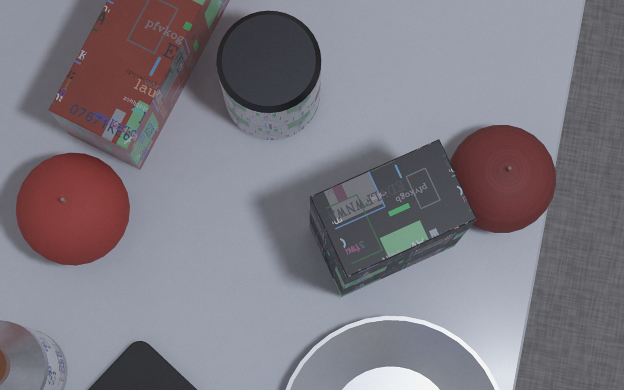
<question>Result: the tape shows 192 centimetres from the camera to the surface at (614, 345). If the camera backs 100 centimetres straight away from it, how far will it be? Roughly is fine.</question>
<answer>That comes to 292 centimetres.</answer>
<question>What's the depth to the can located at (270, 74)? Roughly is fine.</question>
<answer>Depth: 112 centimetres.</answer>
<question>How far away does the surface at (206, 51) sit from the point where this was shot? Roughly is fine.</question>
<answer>That's 124 centimetres.</answer>
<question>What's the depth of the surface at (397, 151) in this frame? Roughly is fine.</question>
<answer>The camera is 123 centimetres from the surface at (397, 151).</answer>
